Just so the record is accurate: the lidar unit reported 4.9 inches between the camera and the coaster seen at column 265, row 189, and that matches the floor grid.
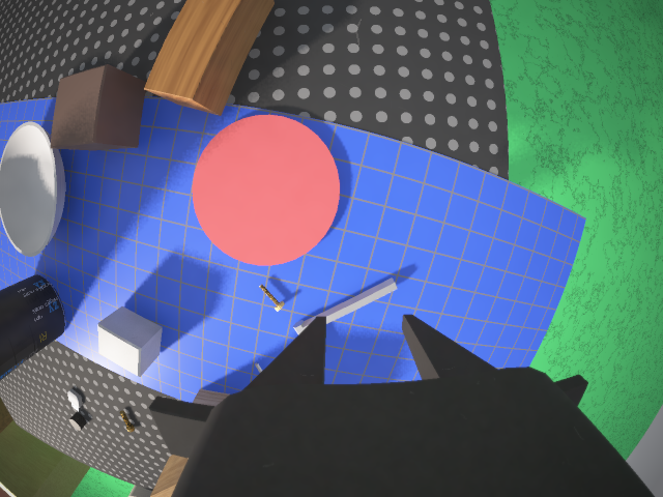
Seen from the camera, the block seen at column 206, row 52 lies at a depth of 3.3 inches.
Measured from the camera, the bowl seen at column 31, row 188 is 4.7 inches away.
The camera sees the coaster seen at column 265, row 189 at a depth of 4.9 inches.
